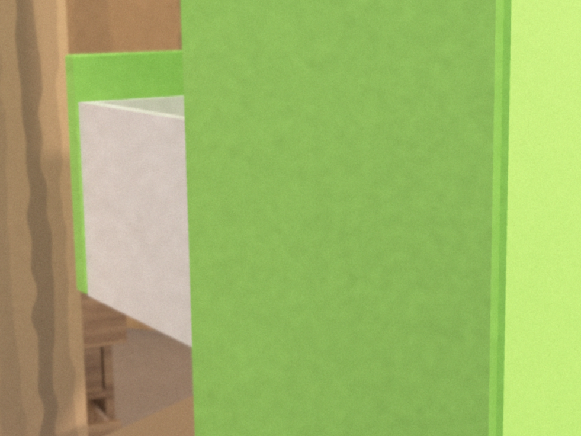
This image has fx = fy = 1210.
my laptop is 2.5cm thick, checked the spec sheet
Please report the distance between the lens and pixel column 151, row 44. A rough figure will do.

394cm, roughly.

